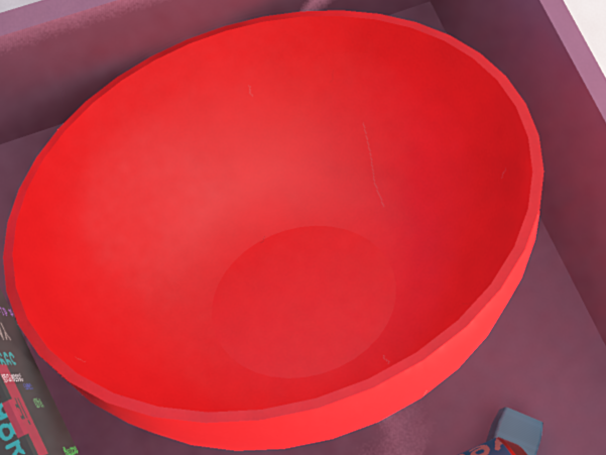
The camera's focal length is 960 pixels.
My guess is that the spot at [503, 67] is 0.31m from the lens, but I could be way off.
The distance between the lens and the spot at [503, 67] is 0.36m.
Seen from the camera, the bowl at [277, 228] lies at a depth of 0.35m.
